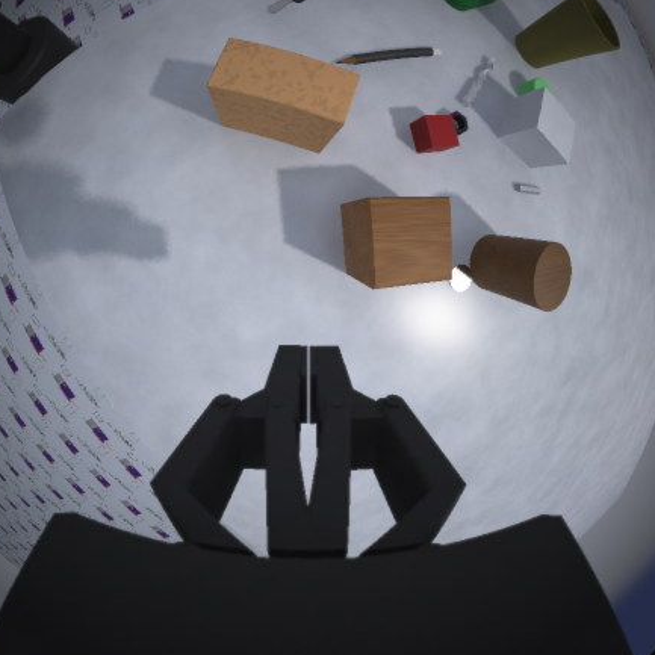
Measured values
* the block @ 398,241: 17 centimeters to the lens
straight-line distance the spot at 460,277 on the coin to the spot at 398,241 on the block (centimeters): 11.6
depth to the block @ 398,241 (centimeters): 17
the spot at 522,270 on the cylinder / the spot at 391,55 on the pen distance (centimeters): 20
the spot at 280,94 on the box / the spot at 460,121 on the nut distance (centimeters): 17.5
